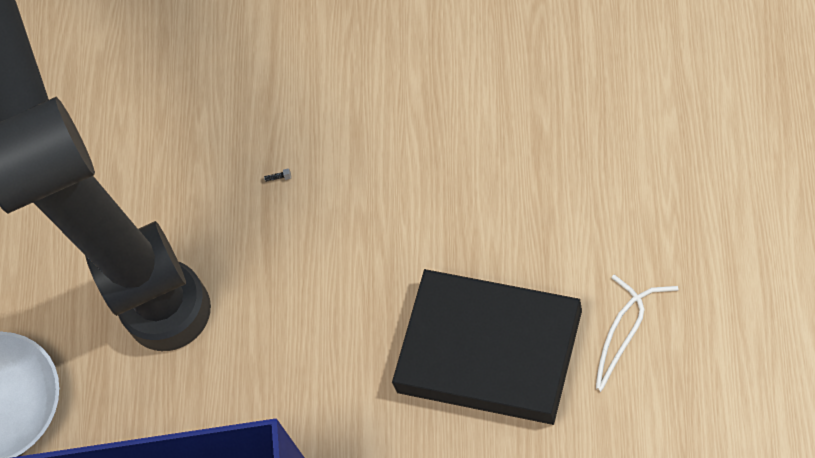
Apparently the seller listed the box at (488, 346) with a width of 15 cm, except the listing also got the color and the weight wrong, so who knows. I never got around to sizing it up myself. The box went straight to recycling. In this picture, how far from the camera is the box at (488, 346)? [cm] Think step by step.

Real span ≈ 13.9 cm
Edge pixels: (407, 329), (569, 362)
Span in pixels = sqrt((569 - 407)^2 + (362 - 329)^2) = 165 px
Focal length ≈ 1720 px
Depth = focal length * real span / span in pixels = 1720 * 13.9 / 165 = 144.9 cm
